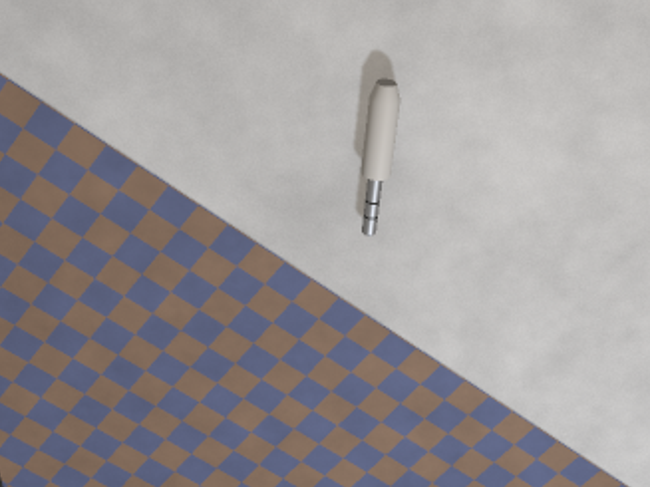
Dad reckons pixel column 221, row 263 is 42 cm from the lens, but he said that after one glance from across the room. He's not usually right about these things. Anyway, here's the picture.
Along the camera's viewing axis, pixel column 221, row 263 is 120 cm out.
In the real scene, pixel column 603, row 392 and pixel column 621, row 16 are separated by 19 cm, point to point.
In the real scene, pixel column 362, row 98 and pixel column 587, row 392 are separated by 19 cm, point to point.
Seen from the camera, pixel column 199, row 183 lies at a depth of 44 cm.
